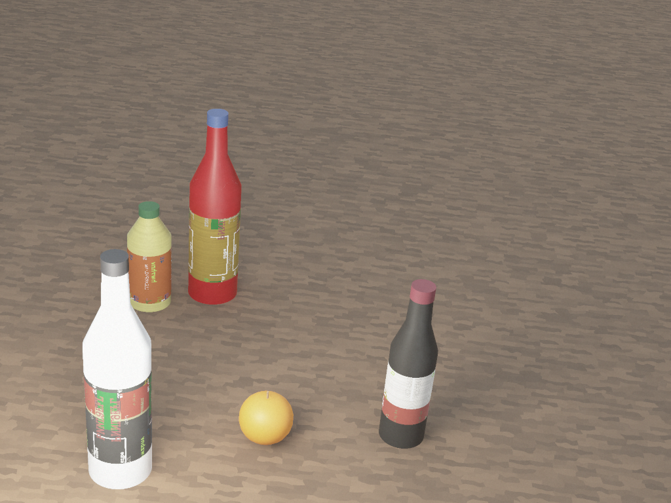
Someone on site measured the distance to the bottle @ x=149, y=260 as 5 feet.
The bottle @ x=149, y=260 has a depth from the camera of 5 feet.
